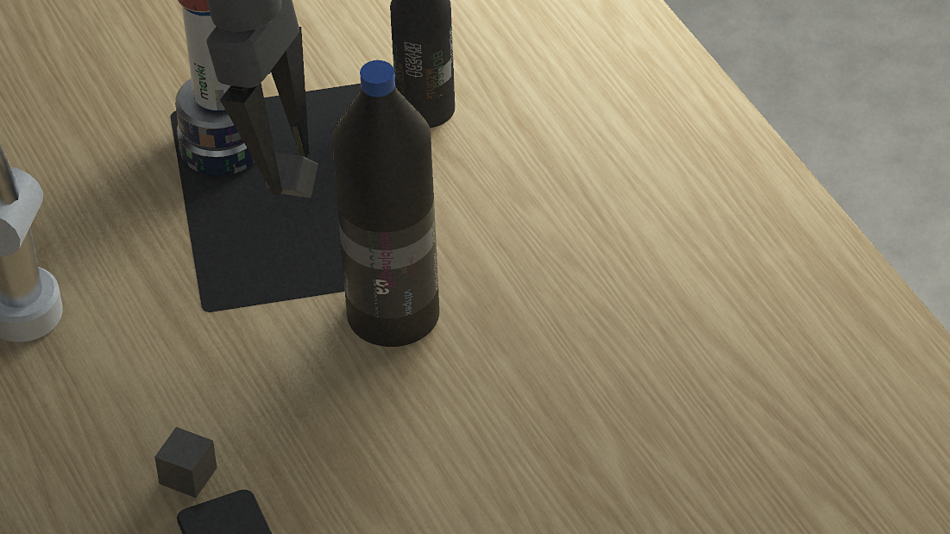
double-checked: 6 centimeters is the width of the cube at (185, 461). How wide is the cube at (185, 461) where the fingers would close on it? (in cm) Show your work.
True size ≈ 6.0 cm (given)
So the width is 6.0 cm.
